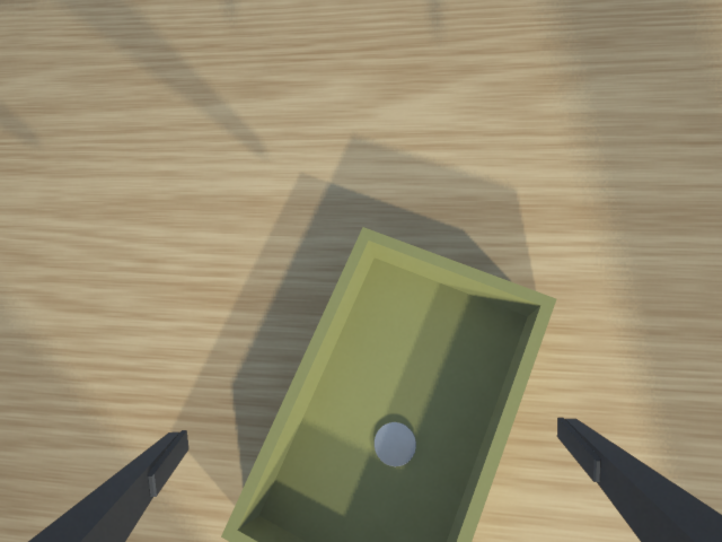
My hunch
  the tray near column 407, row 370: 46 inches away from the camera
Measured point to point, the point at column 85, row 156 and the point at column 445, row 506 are 12 inches apart.
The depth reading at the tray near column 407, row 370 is 9.6 inches.
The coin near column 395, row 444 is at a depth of 9.2 inches.
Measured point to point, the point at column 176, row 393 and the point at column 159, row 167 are 5.6 inches apart.
